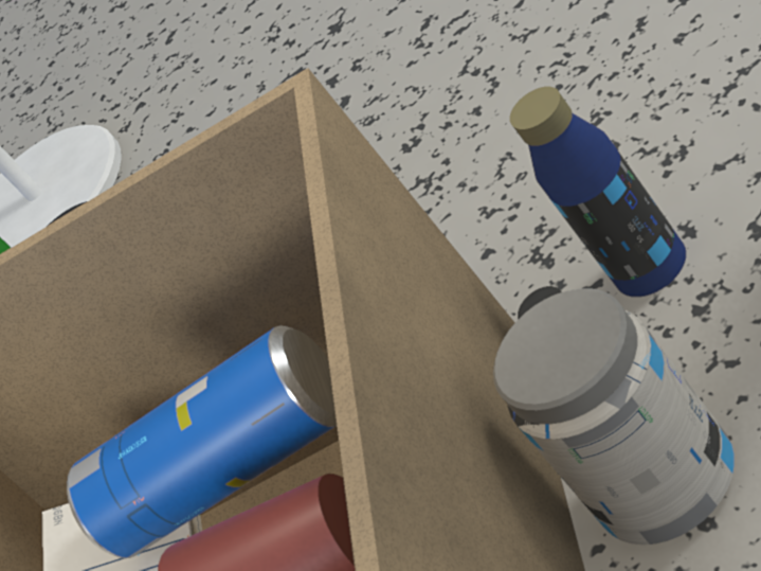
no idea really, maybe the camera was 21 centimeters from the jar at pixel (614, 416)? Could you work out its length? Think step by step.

Depth ≈ 87.4 cm
Opposite edges: (529, 309), (697, 525)
Span in the image = sqrt((697 - 529)^2 + (525 - 309)^2) = 274 px
Focal length ≈ 1850 px
True span = depth * span in the image / focal length = 87.4 * 274 / 1850 = 12.9 cm
